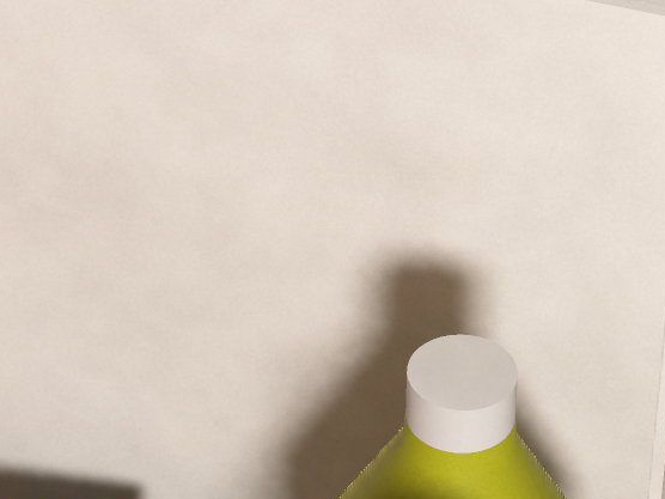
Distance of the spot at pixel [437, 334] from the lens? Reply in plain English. 991 millimetres or so.
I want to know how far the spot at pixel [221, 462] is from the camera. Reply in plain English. It's roughly 1057 millimetres from the lens.
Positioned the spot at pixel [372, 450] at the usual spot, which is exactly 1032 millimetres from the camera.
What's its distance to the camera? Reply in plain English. 1032 millimetres from the camera.
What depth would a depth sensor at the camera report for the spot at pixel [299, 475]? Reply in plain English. The depth is 1050 millimetres.
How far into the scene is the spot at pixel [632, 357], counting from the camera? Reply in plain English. The camera is 972 millimetres from the spot at pixel [632, 357].
